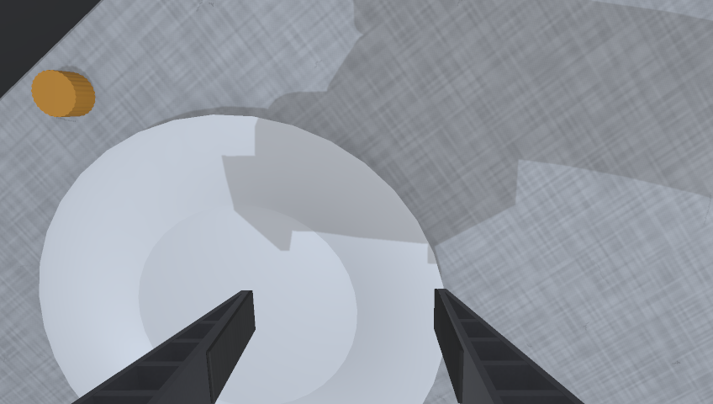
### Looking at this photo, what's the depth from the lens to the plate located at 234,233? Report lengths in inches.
7.9

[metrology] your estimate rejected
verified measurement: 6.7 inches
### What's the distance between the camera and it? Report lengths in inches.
6.7

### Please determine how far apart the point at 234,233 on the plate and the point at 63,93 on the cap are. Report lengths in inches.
3.3

